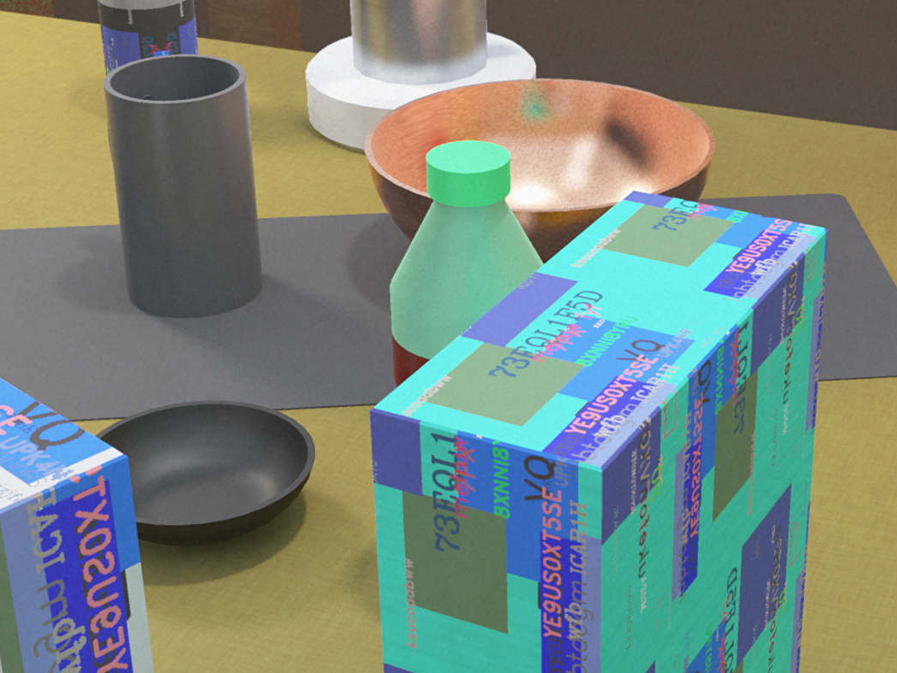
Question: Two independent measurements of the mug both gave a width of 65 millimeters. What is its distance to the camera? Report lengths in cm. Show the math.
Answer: Physical size = 6.5 cm, as given
Edge pixels: (116, 192), (254, 180)
Apparent size = sqrt((254 - 116)^2 + (192 - 180)^2) = 139 px
Focal length: about 1990 px
Distance = focal length * physical size / apparent size = 1990 * 6.5 / 139 = 93.1 cm
